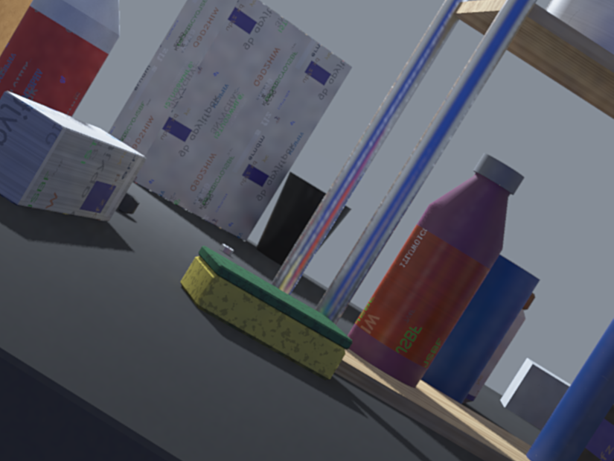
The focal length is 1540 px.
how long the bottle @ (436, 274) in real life About 15 centimetres.
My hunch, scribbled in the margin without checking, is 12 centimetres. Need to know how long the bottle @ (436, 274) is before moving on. I'd put the bottle @ (436, 274) at 15 centimetres.
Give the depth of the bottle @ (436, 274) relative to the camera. Somewhere near 95.9 centimetres.
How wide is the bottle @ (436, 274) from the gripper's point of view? 5.3 centimetres wide.
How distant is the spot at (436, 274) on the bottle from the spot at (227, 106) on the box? That's roughly 50.9 centimetres.
